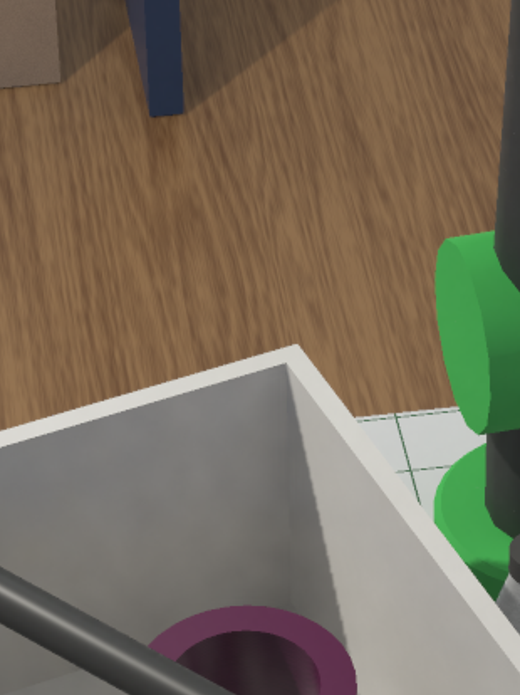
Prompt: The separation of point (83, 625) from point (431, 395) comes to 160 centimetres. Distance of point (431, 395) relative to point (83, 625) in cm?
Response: Straight line: 160 centimetres.

